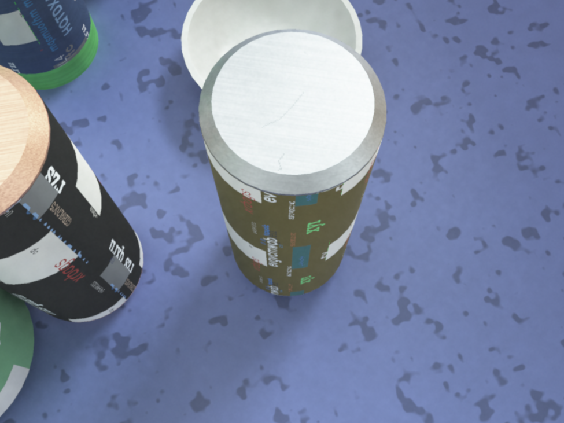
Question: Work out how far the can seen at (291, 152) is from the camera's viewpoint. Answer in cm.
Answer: 16.7 centimeters.

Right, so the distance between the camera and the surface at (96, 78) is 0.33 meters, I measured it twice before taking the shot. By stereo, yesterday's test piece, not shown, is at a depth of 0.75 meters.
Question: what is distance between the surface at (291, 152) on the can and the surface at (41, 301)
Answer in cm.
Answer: 12.9 centimeters.

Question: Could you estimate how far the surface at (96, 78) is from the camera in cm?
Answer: 33 centimeters.

